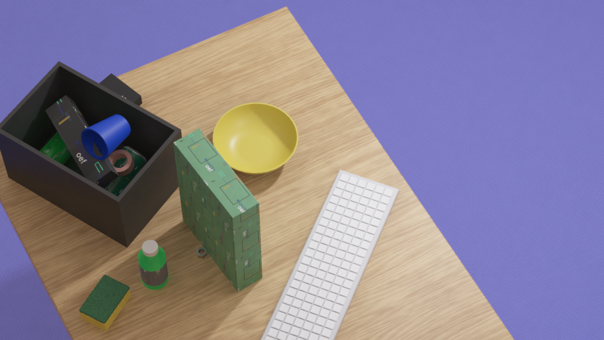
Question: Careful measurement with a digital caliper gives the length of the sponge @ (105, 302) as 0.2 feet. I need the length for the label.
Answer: That's given as 0.2 feet.

